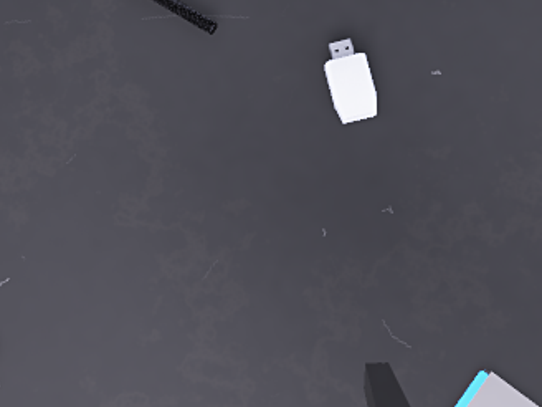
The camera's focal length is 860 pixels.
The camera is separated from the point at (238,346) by 290 mm.
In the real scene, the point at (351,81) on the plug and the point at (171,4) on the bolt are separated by 71 mm, point to point.
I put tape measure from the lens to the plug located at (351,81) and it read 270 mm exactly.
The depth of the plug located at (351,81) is 270 mm.
